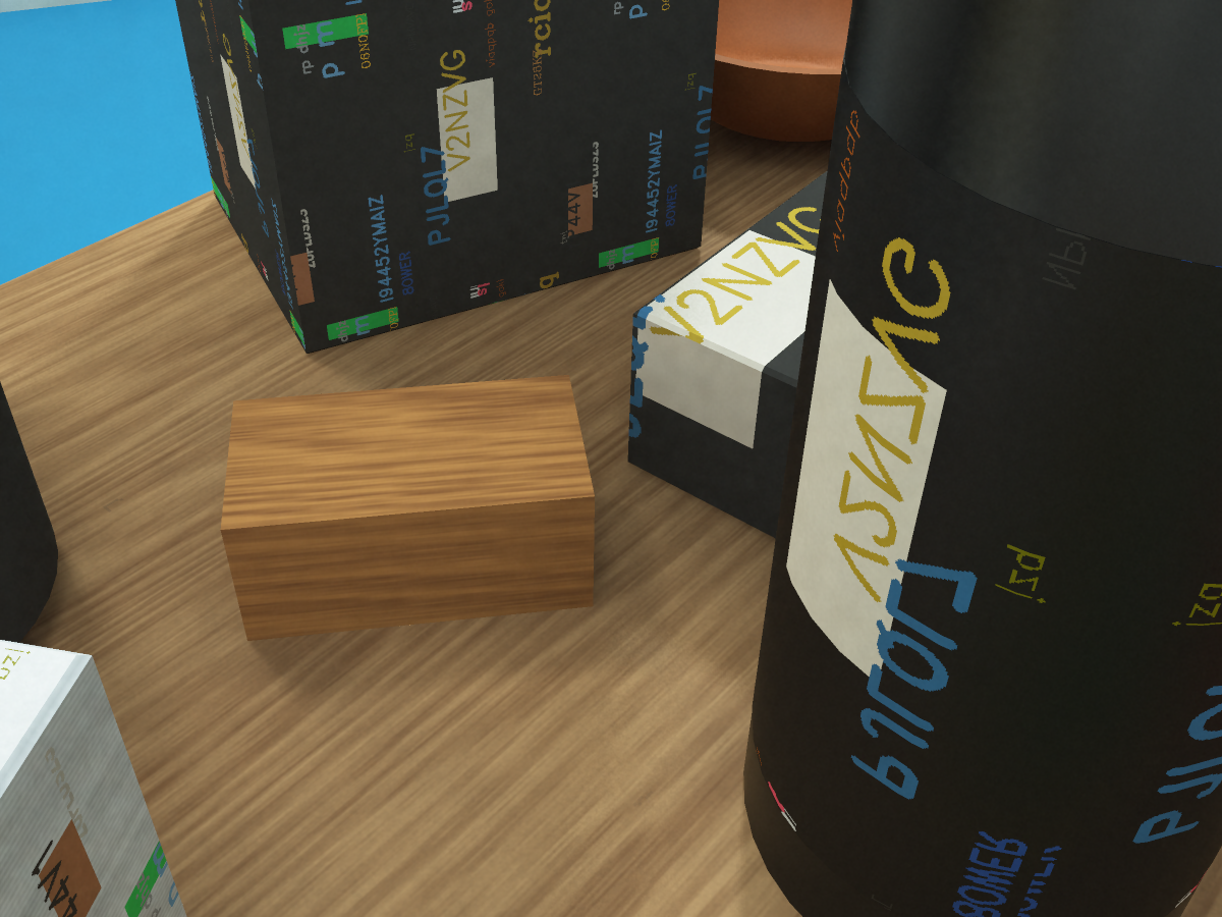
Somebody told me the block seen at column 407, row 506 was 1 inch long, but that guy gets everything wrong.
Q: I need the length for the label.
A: ~2.2 inches
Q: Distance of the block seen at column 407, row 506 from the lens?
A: ~7.9 inches
